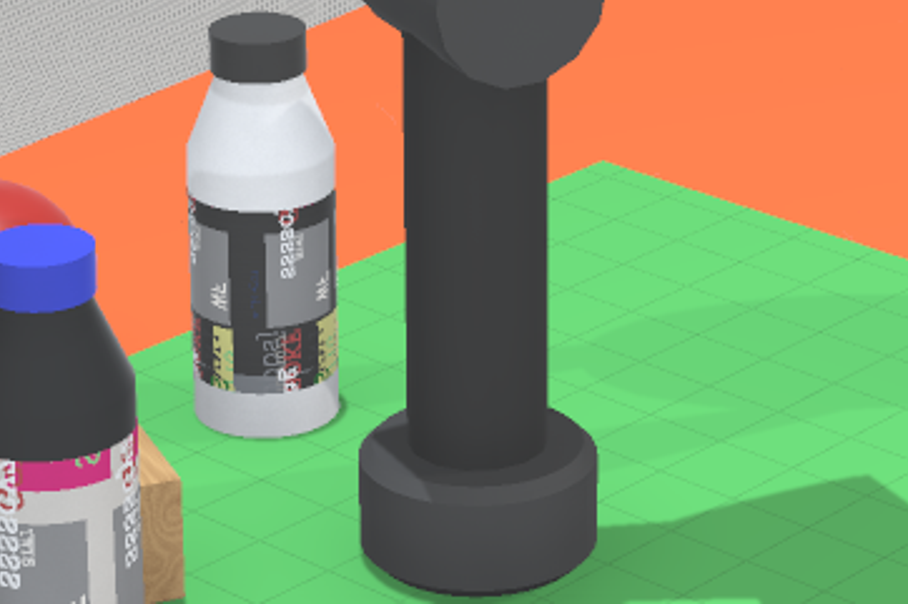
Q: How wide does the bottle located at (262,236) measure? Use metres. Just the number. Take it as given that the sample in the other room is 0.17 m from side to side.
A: 0.04
